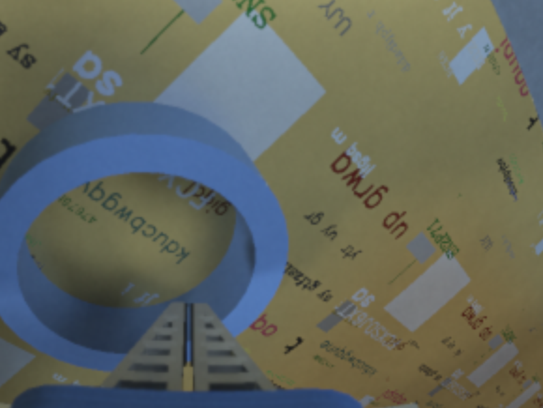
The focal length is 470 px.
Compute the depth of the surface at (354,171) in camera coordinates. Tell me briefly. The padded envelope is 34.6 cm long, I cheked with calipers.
The range from the camera to the surface at (354,171) is 18 cm.
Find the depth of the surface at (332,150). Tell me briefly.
The z-distance from the camera to the surface at (332,150) is 17.1 cm.
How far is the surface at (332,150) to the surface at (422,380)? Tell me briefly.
Measured in 3D, the distance from the surface at (332,150) to the surface at (422,380) is 21.4 cm.
